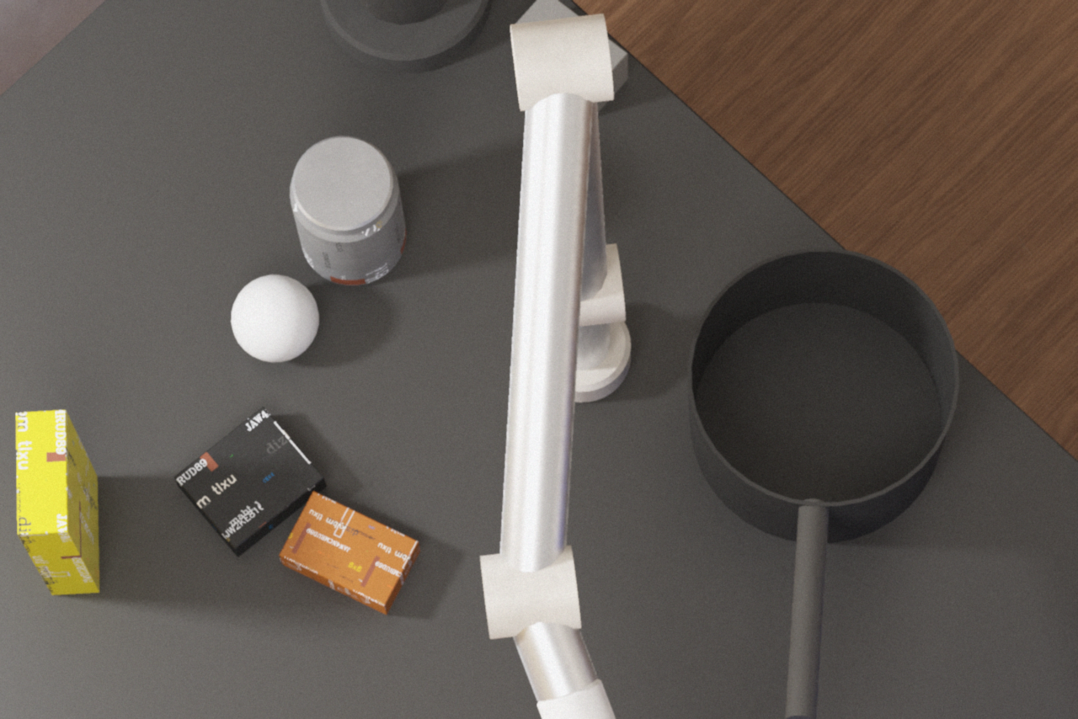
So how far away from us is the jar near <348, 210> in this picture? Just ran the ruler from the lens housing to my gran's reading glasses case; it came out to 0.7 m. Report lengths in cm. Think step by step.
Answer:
Real span ≈ 8.1 cm
Opposite edges: (294, 219), (401, 201)
Apparent span = sqrt((401 - 294)^2 + (219 - 201)^2) = 109 px
Focal length ≈ 3990 px
Distance = focal length * real span / apparent span = 3990 * 8.1 / 109 = 296.5 cm
